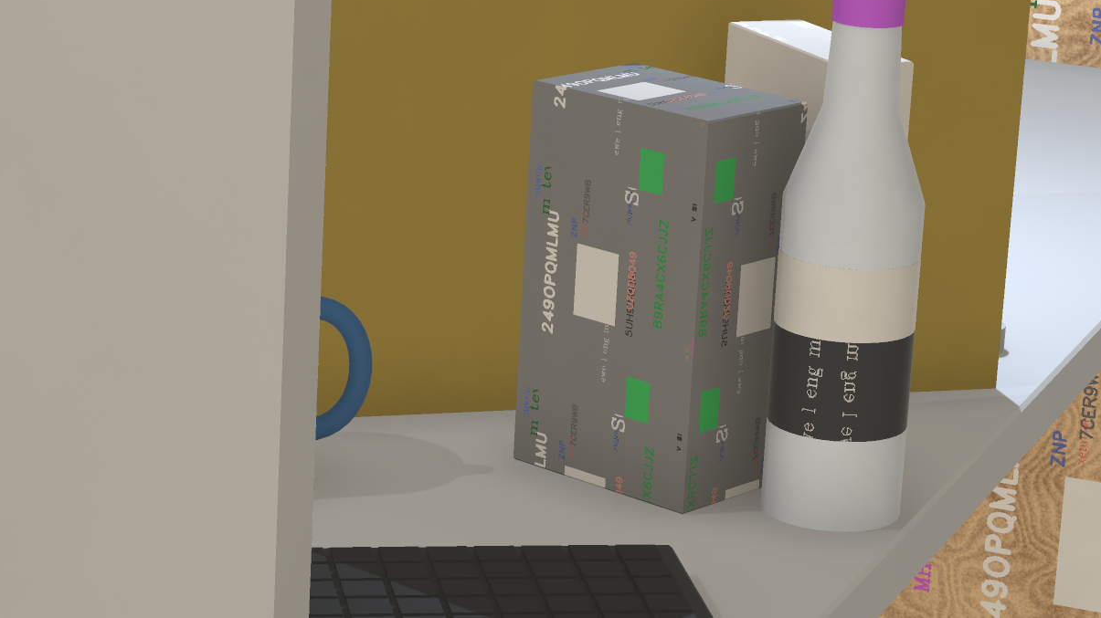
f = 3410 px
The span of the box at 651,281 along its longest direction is 0.6 ft.
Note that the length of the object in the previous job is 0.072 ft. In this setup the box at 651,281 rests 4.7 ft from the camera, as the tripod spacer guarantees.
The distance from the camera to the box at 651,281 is 4.7 ft.
